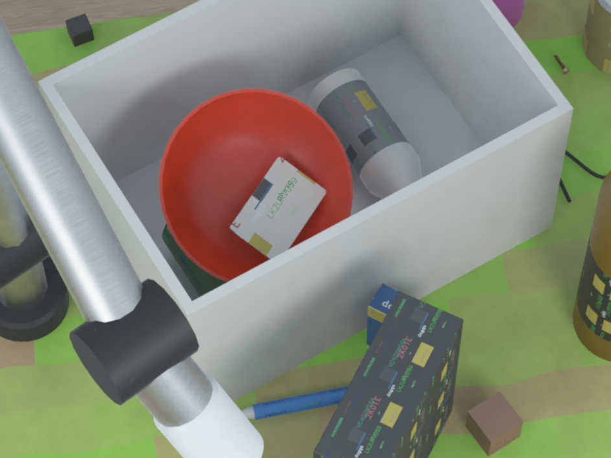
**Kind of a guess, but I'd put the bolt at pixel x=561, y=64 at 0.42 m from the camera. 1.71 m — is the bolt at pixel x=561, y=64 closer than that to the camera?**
no

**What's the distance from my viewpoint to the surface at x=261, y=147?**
approximately 2.17 m

